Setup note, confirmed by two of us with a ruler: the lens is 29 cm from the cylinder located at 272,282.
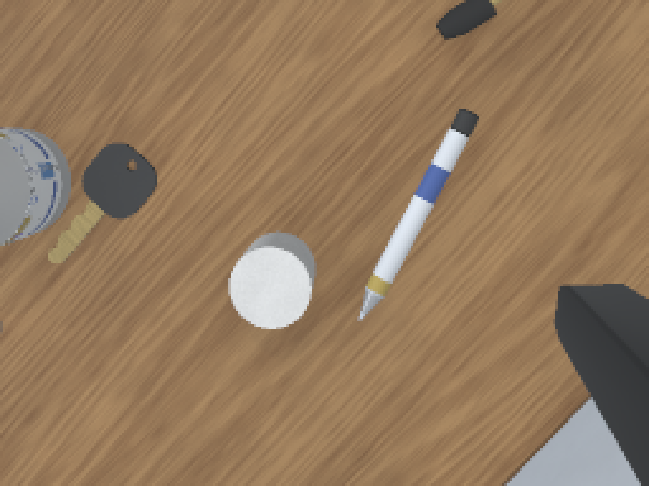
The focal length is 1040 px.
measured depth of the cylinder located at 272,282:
29 cm.
